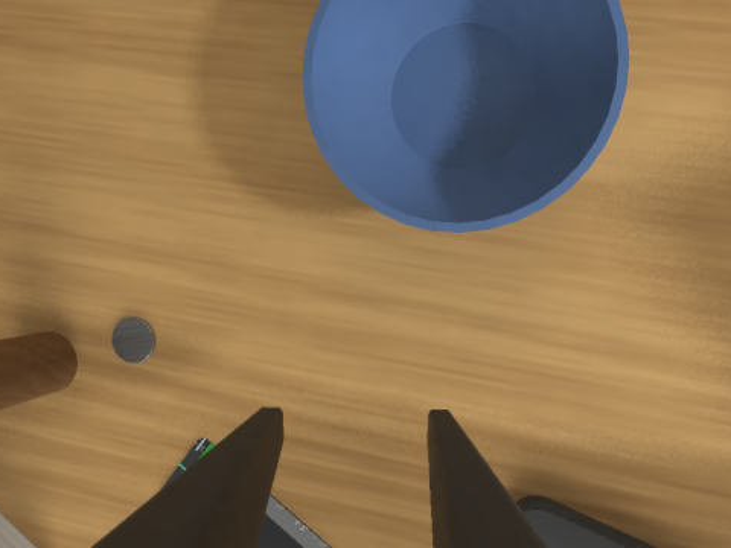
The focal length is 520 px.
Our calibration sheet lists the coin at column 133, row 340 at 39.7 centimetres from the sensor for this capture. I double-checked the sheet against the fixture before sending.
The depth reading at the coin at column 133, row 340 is 39.7 centimetres.
